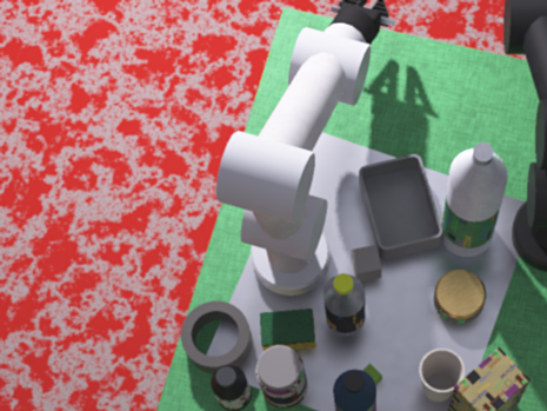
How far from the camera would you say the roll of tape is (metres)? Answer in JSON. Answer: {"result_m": 1.89}
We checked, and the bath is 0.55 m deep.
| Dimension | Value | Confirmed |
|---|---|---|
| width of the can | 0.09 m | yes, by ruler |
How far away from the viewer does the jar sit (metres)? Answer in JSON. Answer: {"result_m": 1.92}
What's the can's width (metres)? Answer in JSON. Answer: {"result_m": 0.09}
